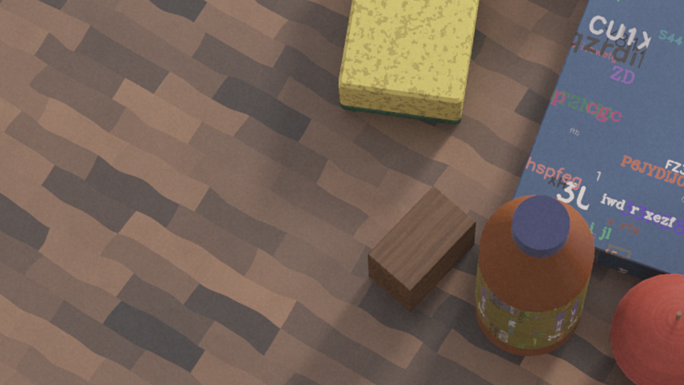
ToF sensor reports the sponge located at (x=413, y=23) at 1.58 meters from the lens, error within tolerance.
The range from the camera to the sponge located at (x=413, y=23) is 1.58 meters.
